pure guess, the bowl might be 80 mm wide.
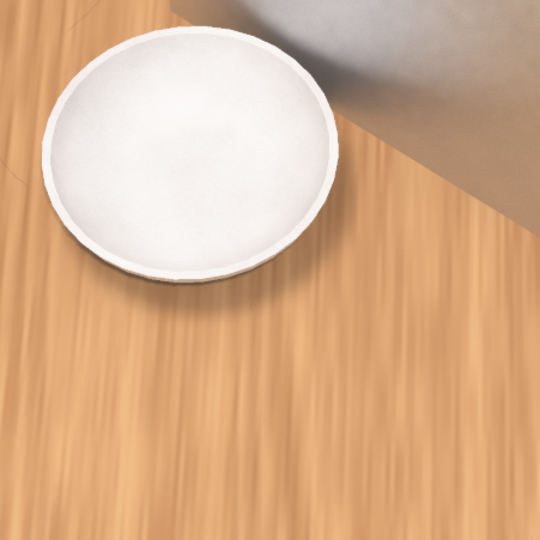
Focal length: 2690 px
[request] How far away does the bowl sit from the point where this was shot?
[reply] ~966 mm
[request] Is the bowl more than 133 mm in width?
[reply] no
